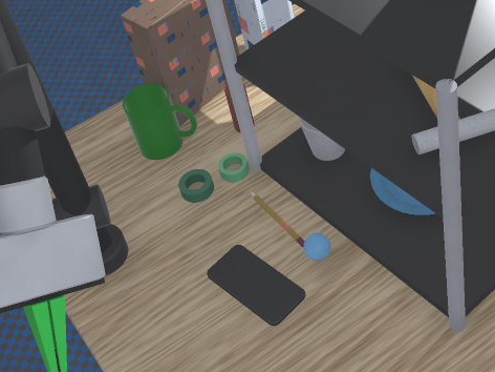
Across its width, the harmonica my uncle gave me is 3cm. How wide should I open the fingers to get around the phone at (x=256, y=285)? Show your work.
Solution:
Depth ≈ 135.4 cm
Opposite edges: (242, 302), (270, 265)
Size in the image = √((270 − 242)² + (302 − 265)²) = 46 px
Focal length ≈ 950 px
Physical size = depth × size in the image / focal length = 135.4 × 46 / 950 = 6.6 cm
